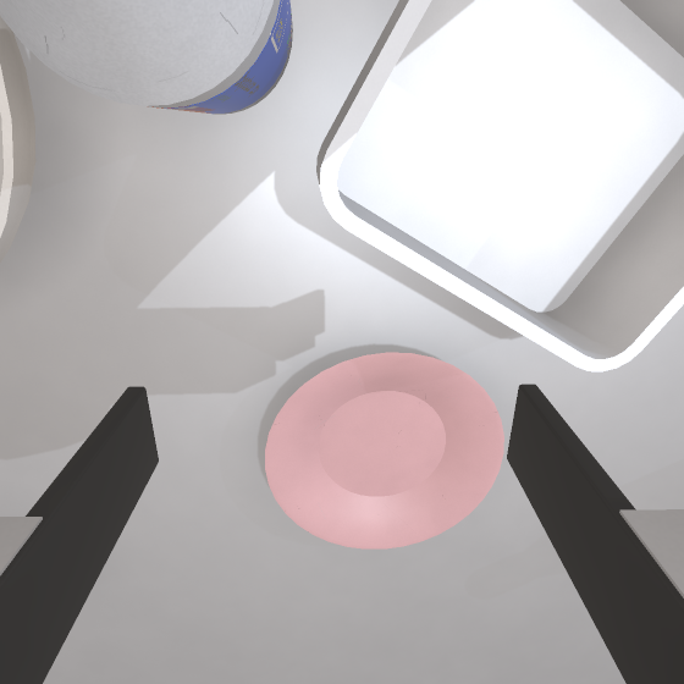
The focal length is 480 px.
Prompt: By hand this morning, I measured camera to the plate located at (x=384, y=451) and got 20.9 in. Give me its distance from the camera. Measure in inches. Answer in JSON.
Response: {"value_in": 20.9}

